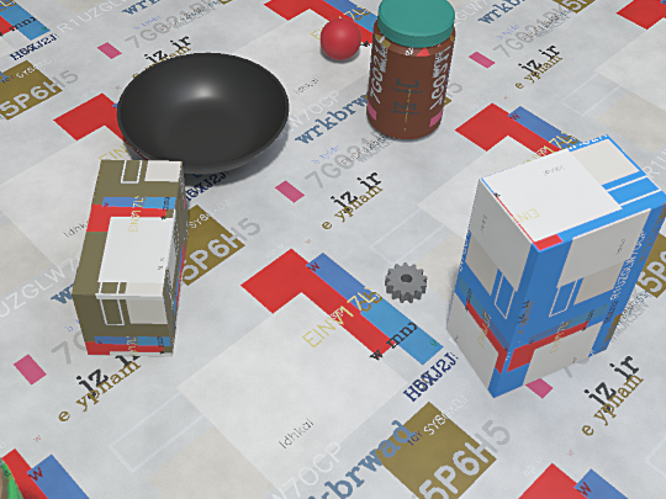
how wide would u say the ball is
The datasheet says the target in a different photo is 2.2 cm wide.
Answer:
3.8 cm
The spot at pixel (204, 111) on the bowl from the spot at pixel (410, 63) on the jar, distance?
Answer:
19.8 cm
